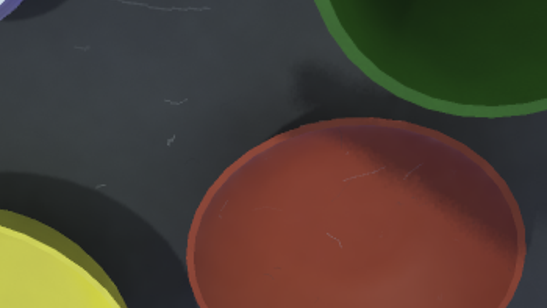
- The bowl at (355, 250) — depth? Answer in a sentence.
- The camera sees the bowl at (355, 250) at a depth of 29.9 centimeters.
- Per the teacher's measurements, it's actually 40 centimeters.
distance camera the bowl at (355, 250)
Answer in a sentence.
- In camera coordinates, the bowl at (355, 250) has a depth of 40 centimeters.
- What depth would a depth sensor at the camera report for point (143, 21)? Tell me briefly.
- The distance from the camera to point (143, 21) is 33.4 centimeters.
